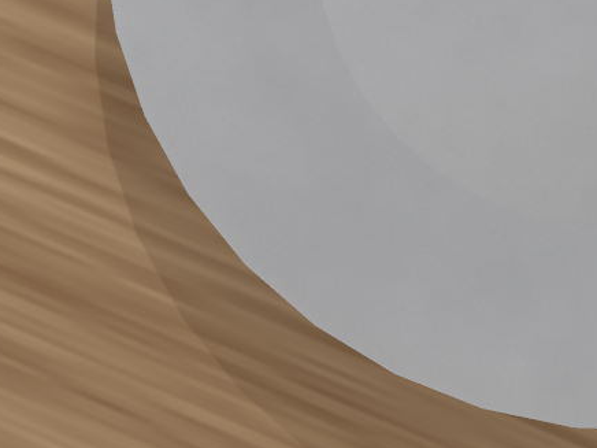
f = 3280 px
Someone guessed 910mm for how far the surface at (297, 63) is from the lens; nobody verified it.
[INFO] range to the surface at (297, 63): 859mm
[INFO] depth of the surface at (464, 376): 827mm
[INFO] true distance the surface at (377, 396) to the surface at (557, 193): 71mm
